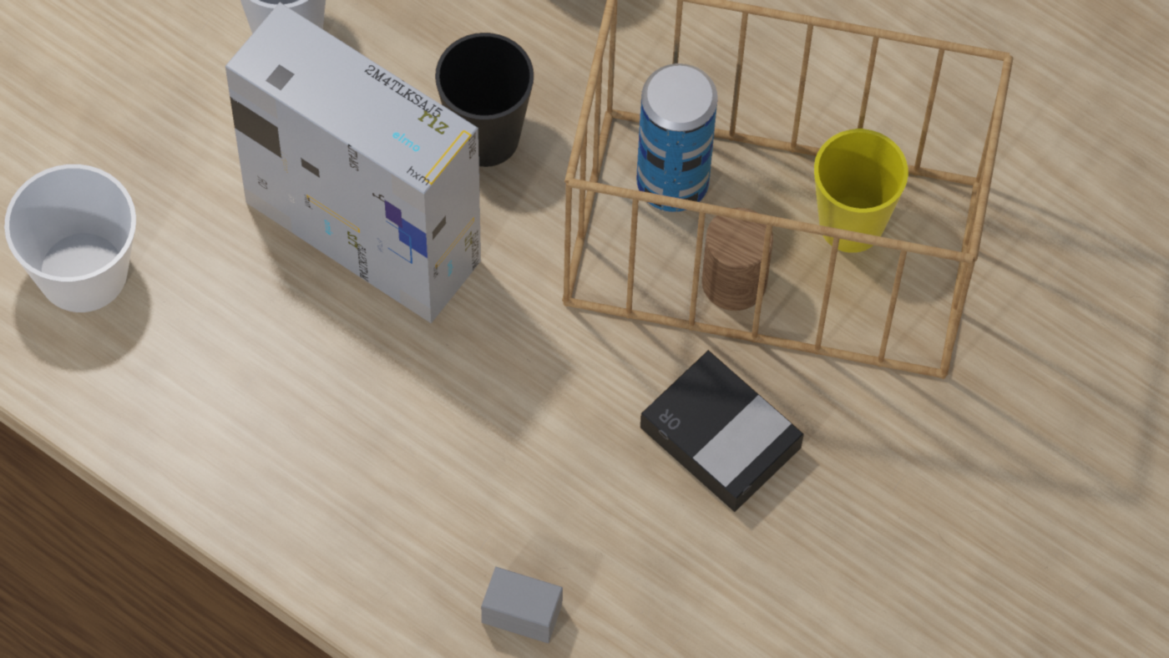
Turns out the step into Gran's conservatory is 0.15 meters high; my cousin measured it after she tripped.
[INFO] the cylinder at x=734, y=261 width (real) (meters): 0.04
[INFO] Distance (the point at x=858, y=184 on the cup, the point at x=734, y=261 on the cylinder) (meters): 0.14
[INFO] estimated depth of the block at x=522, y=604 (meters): 2.5
